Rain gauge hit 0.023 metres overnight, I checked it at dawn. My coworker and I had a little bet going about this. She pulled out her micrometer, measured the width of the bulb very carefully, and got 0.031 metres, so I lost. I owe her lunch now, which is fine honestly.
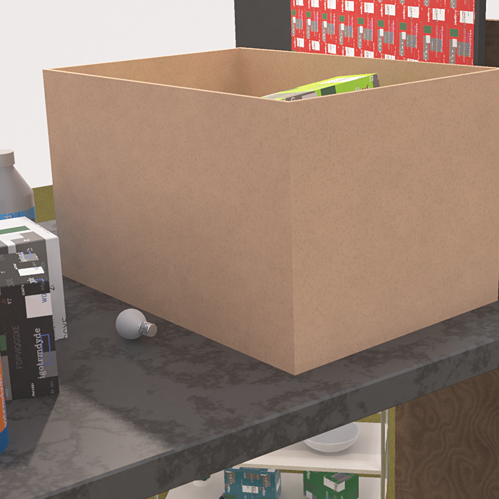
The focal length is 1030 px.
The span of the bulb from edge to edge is 0.031 metres.
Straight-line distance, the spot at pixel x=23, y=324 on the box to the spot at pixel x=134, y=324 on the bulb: 0.172 metres.
